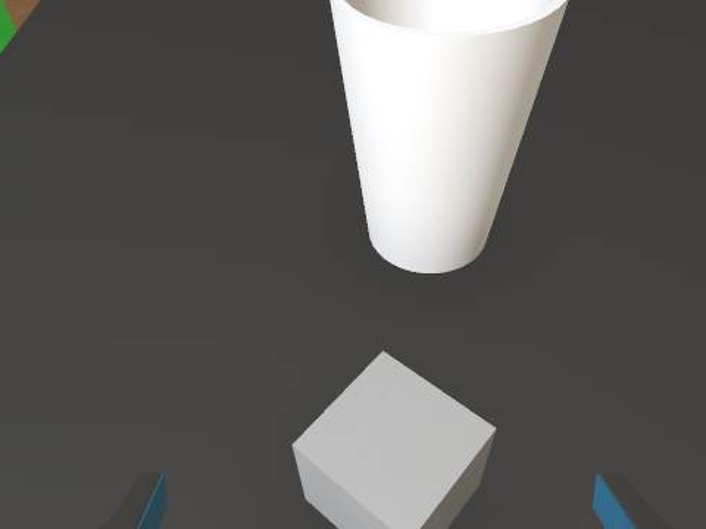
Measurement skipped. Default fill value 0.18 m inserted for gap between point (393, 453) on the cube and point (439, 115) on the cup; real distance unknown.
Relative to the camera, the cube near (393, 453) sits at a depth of 0.16 m.
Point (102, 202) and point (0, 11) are 2.13 m apart.
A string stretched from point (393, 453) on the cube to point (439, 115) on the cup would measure 0.1 m.
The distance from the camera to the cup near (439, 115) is 0.19 m.
